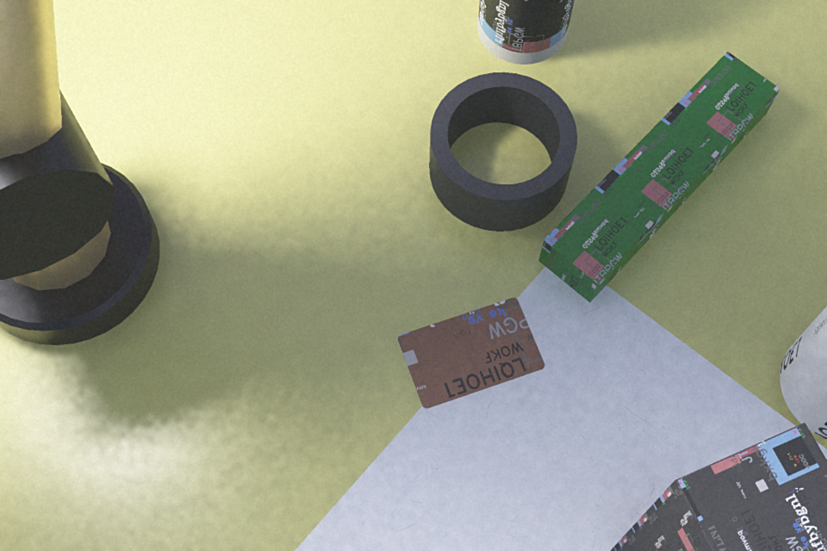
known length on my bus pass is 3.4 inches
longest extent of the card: 3.4 inches
